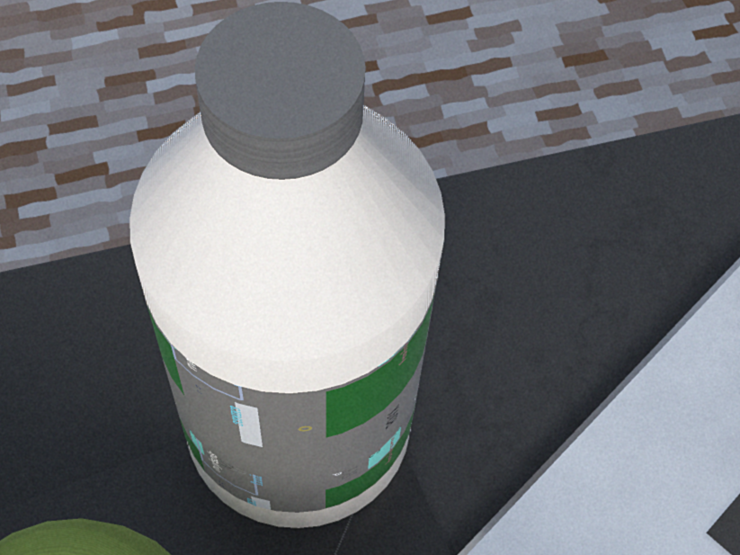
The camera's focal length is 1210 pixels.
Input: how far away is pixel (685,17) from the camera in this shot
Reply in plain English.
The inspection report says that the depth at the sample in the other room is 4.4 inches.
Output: 49.8 inches or so.
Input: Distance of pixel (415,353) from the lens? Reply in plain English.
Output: That's 11 inches.
